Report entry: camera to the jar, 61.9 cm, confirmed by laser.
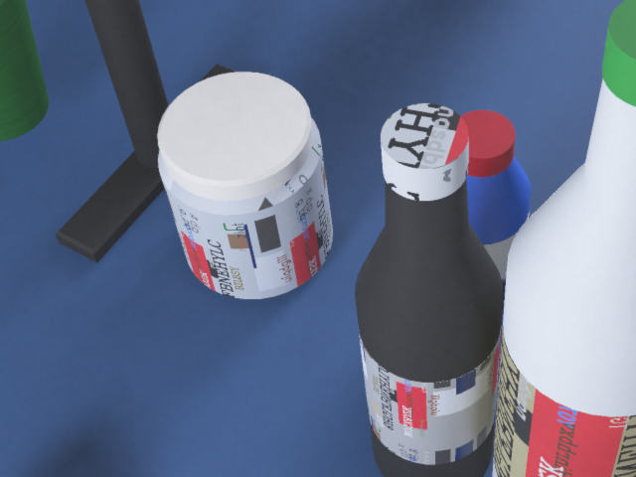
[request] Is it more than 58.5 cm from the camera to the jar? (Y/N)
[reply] Y
